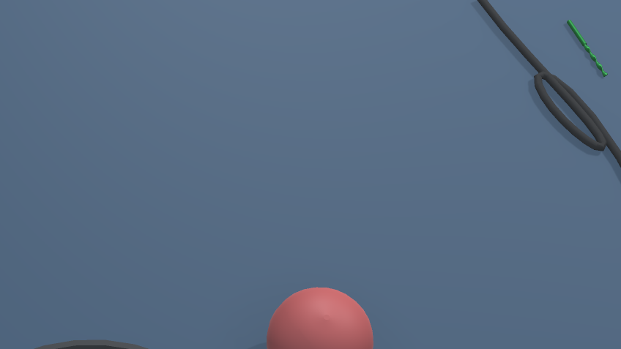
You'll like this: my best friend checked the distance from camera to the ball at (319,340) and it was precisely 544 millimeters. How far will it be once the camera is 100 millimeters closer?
444 millimeters
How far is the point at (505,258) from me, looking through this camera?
roughly 647 millimeters
